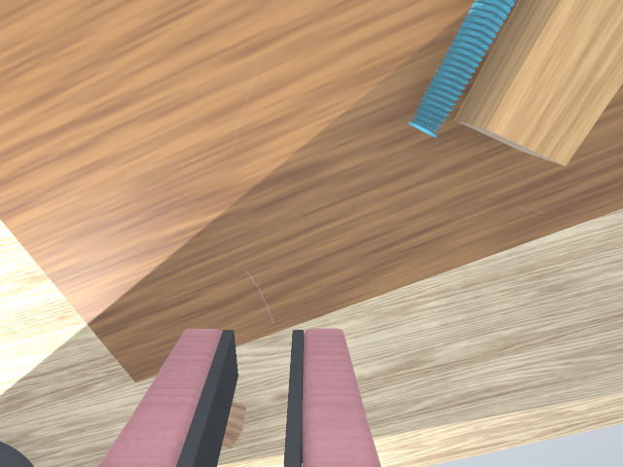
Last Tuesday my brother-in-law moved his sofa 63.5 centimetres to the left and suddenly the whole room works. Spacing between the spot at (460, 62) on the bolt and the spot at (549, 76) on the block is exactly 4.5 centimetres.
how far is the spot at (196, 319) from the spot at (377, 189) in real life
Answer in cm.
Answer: 17.8 centimetres.
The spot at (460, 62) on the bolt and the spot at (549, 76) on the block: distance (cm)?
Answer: 4.5 centimetres.
